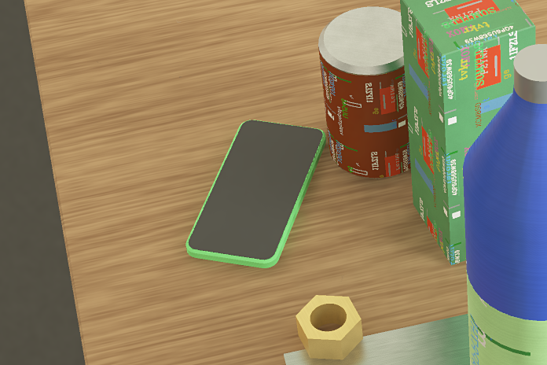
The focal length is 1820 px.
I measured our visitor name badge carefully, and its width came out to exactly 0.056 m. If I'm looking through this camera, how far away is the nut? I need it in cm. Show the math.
Real size ≈ 4.3 cm
Edges: (297, 327), (361, 327)
Size in the image = 361 - 297 = 64 px
Distance from the camera = focal length × real size / size in the image = 1820 × 4.3 / 64 = 122.3 cm
